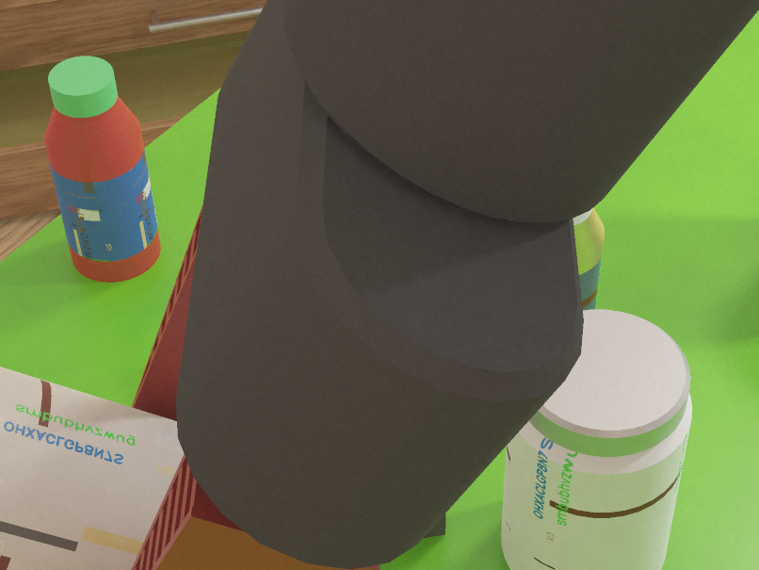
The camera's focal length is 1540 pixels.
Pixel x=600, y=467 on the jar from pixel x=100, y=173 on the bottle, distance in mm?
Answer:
297
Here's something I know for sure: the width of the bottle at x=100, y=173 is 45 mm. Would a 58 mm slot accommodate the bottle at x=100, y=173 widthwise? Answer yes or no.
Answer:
Yes.
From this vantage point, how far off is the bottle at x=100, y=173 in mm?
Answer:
736
